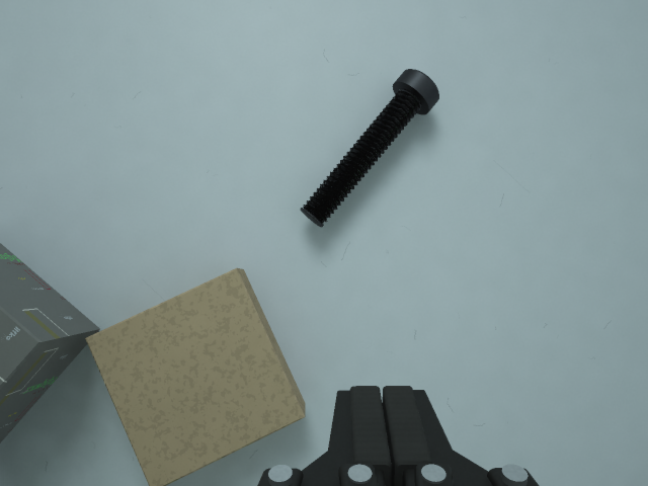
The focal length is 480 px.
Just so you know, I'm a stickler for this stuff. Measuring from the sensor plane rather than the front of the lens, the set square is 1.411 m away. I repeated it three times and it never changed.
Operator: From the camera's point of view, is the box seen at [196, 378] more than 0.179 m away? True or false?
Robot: true
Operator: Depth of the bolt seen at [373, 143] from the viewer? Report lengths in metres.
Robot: 0.255 m
